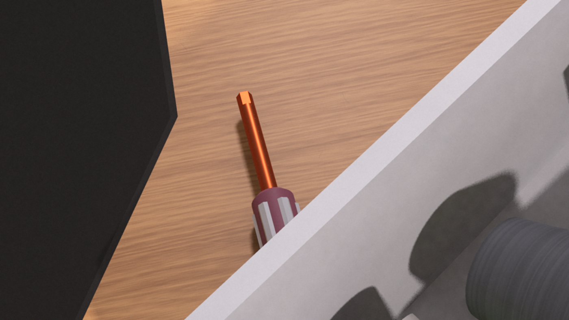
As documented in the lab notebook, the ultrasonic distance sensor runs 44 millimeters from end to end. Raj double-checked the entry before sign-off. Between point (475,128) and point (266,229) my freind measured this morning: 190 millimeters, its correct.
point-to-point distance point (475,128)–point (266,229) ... 190 millimeters
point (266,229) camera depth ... 883 millimeters
